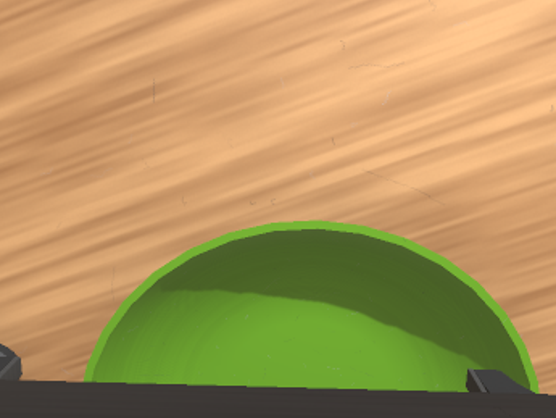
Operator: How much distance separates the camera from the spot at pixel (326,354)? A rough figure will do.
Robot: About 24 cm
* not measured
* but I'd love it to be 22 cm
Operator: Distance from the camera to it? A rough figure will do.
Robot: About 24 cm
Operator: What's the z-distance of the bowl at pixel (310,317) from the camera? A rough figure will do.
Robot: About 23 cm
